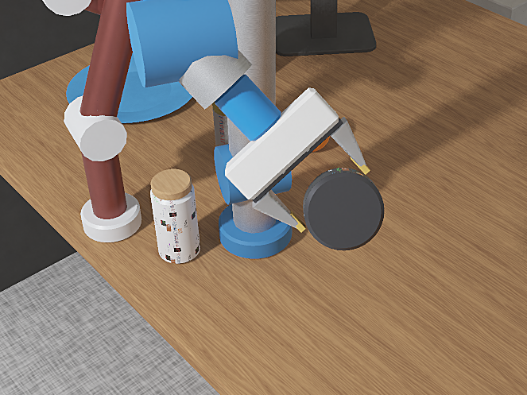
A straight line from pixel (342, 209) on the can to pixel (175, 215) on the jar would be 422 millimeters long.
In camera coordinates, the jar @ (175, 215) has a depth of 1259 millimeters.
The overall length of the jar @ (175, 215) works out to 148 millimeters.
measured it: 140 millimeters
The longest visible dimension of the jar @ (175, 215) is 140 millimeters.
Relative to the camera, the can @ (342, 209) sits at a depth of 852 millimeters.
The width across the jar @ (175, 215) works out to 59 millimeters.
